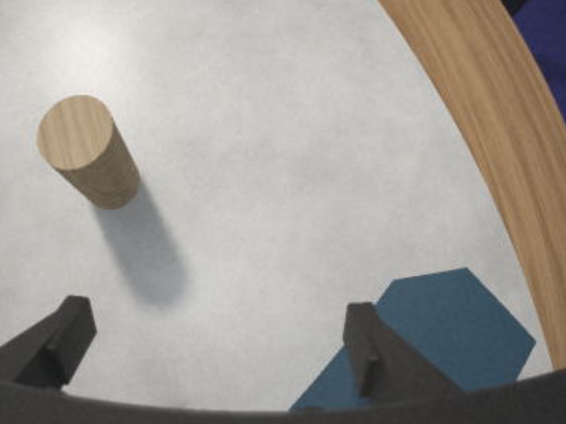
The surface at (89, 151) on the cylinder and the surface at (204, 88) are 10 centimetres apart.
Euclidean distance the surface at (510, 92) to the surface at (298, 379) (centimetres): 26
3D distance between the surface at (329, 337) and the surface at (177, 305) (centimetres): 8
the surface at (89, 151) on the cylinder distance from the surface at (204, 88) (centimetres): 10
